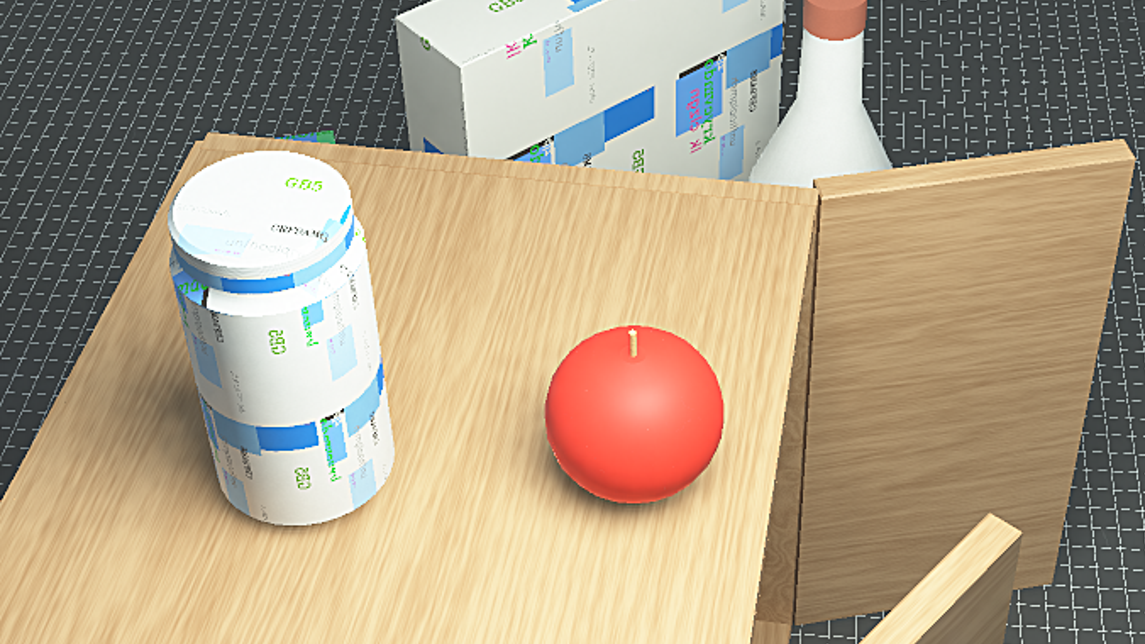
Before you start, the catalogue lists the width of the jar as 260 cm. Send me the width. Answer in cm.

About 6.1 cm, going by the photo. Is 260 cm a typo?

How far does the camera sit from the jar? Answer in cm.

62.3 cm

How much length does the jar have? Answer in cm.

13.2 cm

